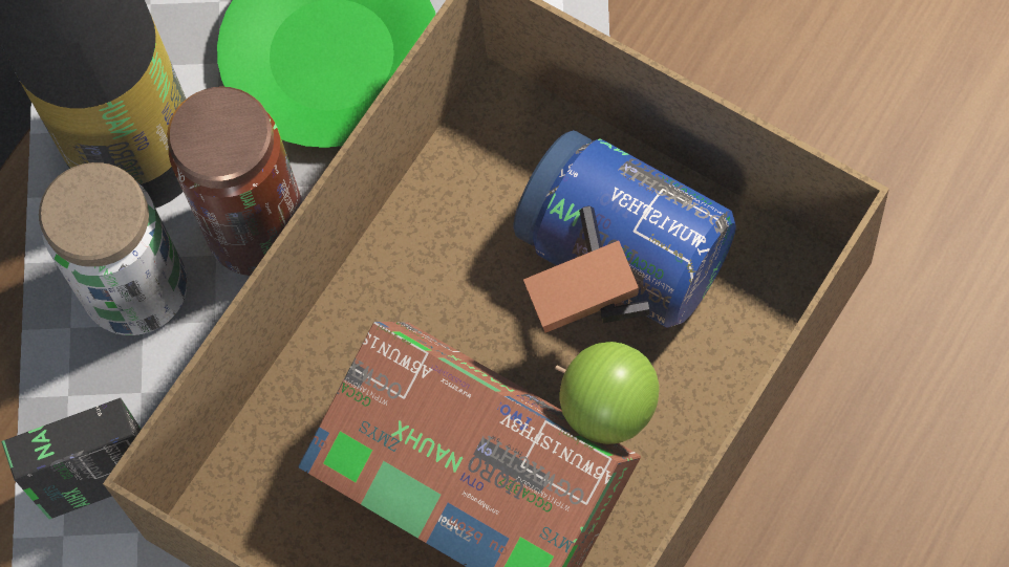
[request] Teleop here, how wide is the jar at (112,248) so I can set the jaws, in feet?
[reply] 0.2
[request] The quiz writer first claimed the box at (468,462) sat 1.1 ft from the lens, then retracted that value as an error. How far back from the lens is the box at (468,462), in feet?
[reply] 4.6
